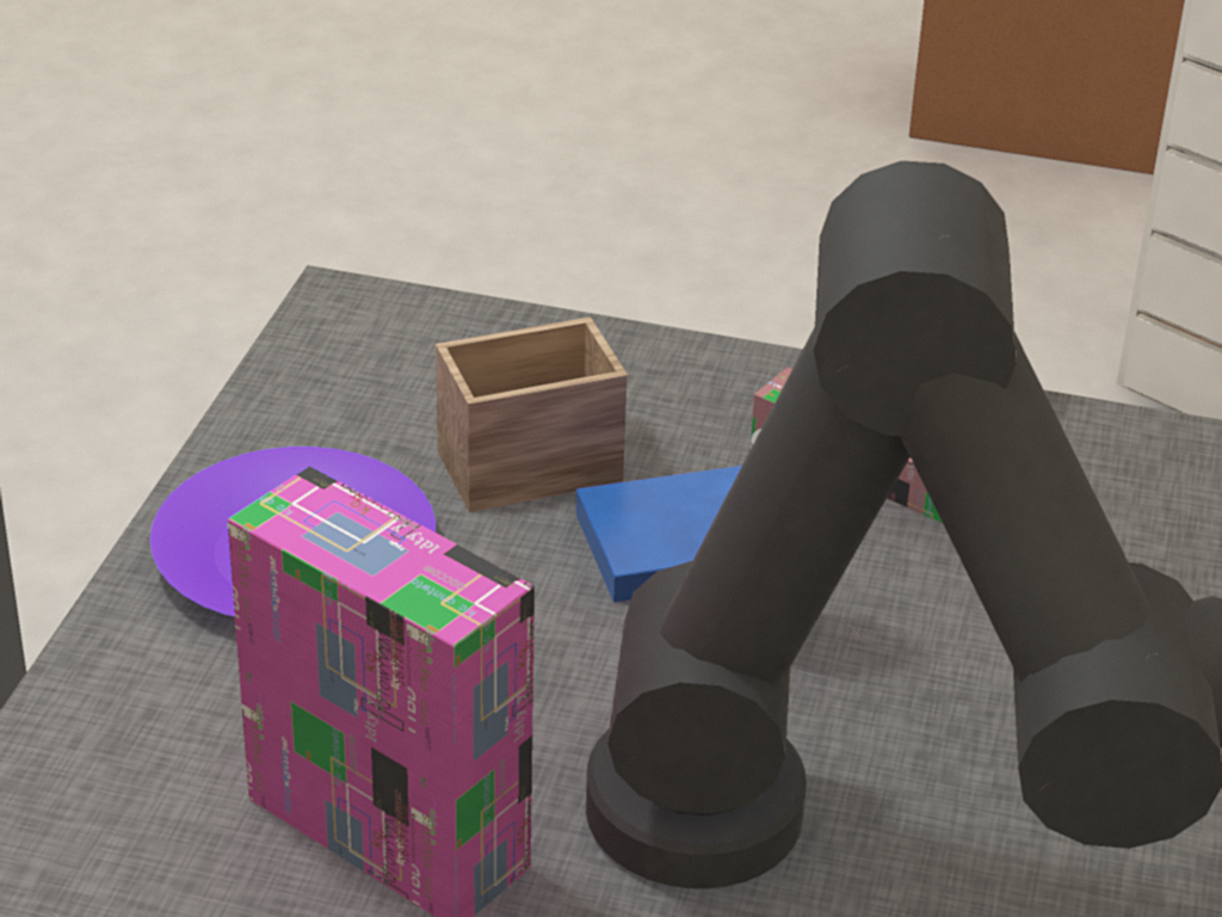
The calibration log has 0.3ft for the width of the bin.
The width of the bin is 0.3ft.
